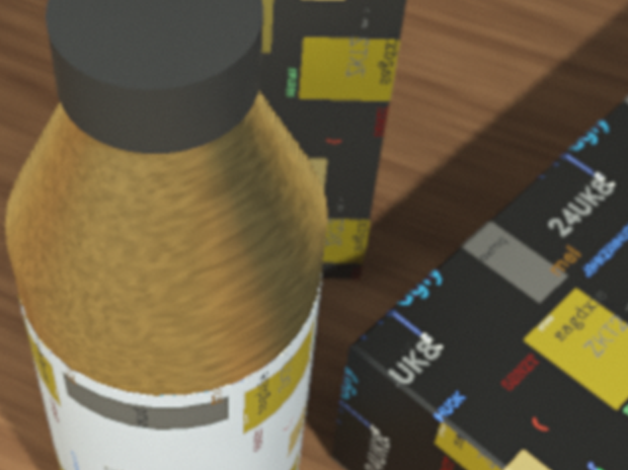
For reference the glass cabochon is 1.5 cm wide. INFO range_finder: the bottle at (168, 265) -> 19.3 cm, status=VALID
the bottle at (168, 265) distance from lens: 19.3 cm.
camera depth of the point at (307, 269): 21 cm.
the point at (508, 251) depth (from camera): 28.6 cm.
